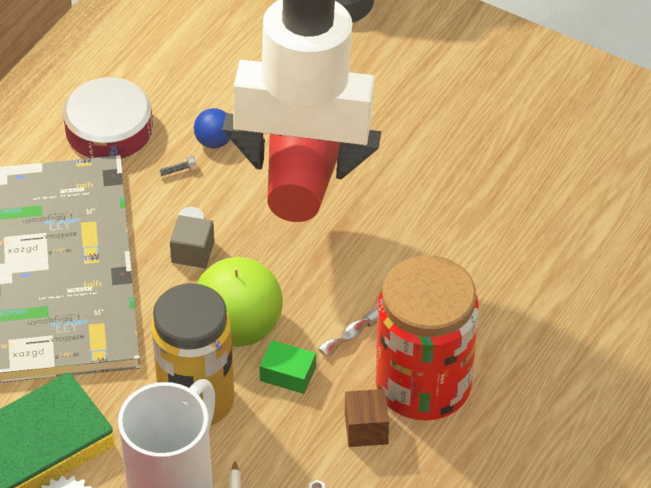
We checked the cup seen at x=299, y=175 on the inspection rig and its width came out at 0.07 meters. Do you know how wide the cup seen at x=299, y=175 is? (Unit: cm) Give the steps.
Actual size ≈ 7.0 cm (from the question)
No estimate is needed, so the answer is 7.0 cm.
